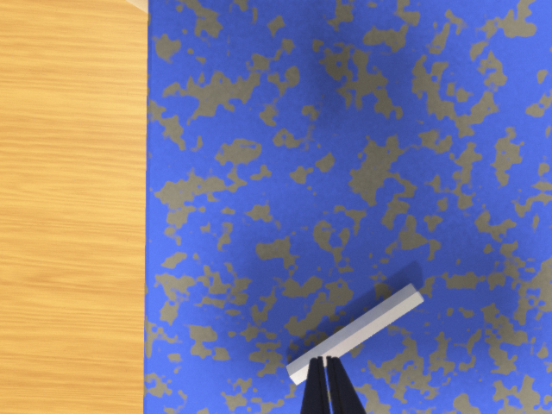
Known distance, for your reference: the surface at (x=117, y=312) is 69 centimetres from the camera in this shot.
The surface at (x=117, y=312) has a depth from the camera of 69 centimetres.
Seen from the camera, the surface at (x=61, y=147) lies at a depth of 64 centimetres.
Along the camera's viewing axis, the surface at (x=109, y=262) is 67 centimetres out.
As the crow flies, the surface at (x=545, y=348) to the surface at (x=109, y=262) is 60 centimetres.
